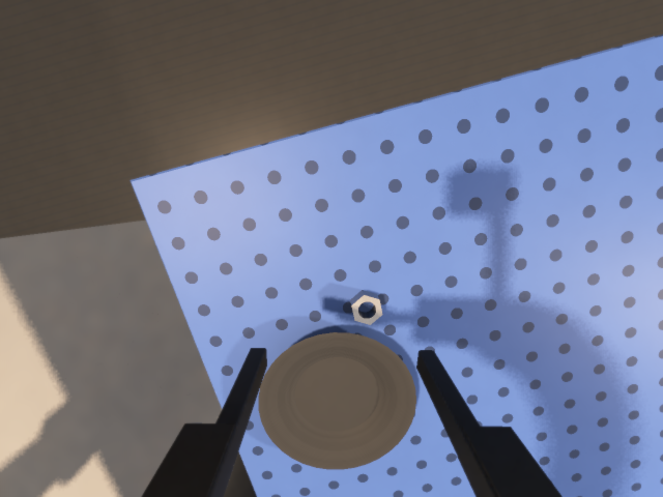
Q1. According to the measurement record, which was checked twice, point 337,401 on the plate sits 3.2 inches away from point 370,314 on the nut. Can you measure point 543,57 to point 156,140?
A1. The distance from point 543,57 to point 156,140 is 49.5 inches.

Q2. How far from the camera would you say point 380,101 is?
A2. Point 380,101 sits 32.9 inches from the camera.

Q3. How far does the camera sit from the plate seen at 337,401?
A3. The camera is separated from the plate seen at 337,401 by 8.4 inches.

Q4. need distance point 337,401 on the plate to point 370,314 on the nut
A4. The Euclidean distance from point 337,401 on the plate to point 370,314 on the nut measures 3.2 inches.

